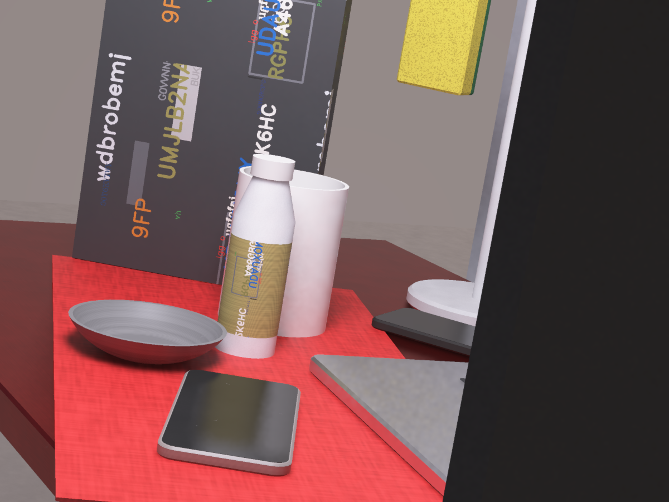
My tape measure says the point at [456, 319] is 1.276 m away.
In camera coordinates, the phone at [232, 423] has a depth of 0.9 m.
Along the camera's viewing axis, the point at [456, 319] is 1.276 m out.
